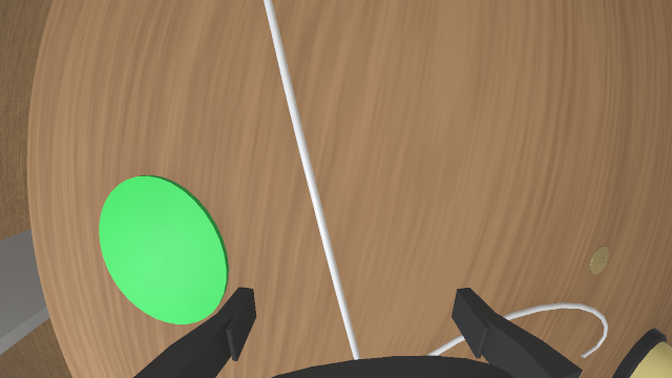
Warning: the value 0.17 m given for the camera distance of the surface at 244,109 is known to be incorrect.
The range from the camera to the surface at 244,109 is 0.134 m.
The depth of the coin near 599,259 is 0.145 m.
